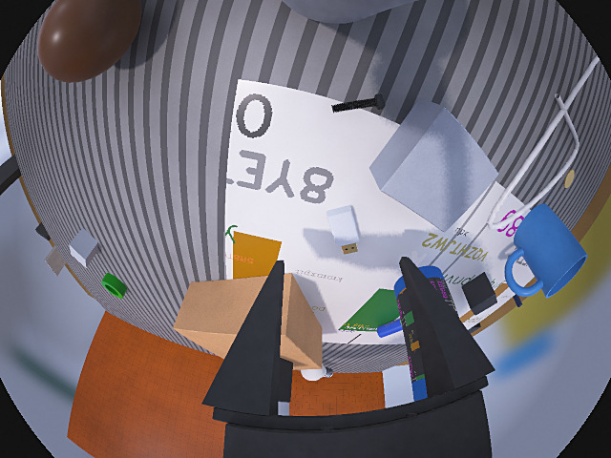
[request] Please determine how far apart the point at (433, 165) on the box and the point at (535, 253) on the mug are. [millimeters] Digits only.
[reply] 179
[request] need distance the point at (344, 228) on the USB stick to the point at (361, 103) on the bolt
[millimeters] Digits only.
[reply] 86
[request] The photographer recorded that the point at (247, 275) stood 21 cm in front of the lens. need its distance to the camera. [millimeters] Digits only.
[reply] 210
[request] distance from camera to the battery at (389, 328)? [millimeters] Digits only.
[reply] 269
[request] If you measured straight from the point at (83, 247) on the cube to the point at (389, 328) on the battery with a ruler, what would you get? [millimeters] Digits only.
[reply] 455
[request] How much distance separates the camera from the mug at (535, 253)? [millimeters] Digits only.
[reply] 123
